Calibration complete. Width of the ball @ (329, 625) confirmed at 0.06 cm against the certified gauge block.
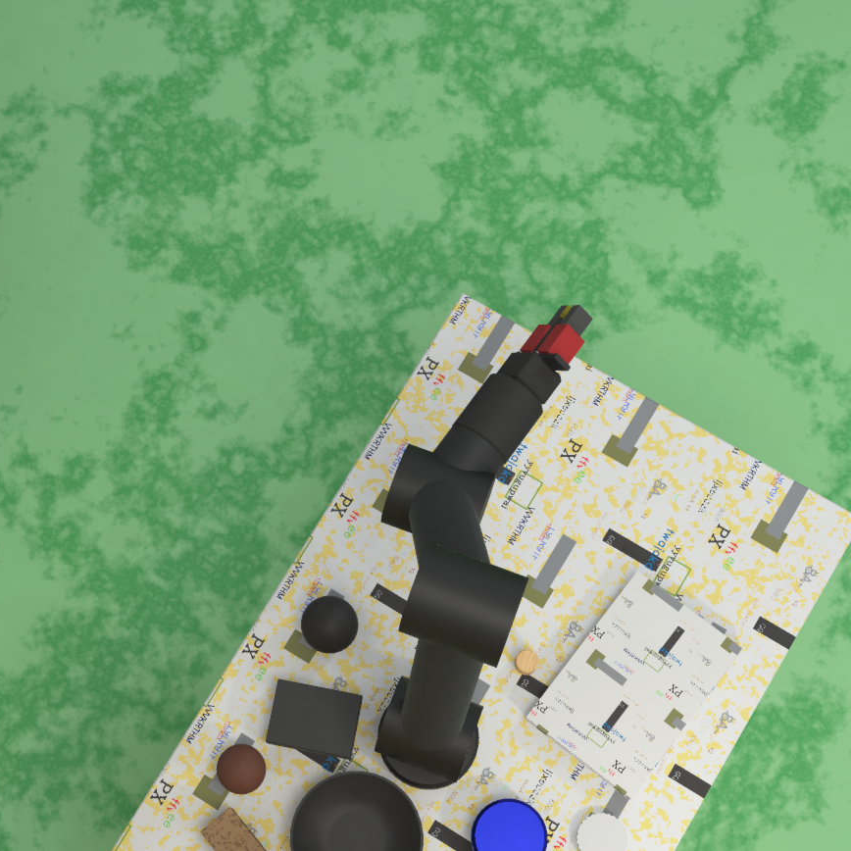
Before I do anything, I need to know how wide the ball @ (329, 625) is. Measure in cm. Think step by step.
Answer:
0.06 cm can't be right, so I'll go by the picture.
Distance from the camera ≈ 221.1 cm
Endpoints: (309, 604), (349, 644)
Size in pixels = √((349 - 309)² + (644 - 604)²) = 57 px
Focal length ≈ 1930 px
Real size = distance from the camera × size in pixels / focal length = 221.1 × 57 / 1930 = 6.5 cm
